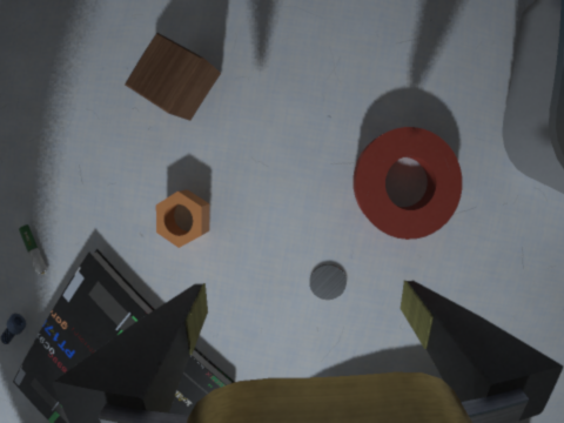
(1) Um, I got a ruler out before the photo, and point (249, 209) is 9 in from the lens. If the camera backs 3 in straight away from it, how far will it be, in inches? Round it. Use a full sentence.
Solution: It works out to 12 in.
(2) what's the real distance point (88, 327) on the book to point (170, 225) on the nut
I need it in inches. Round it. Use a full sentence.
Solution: Going straight from point (88, 327) on the book to point (170, 225) on the nut covers 5 in.
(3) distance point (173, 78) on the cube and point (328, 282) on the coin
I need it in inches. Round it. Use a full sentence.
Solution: The direct distance between point (173, 78) on the cube and point (328, 282) on the coin works out to 6 in.
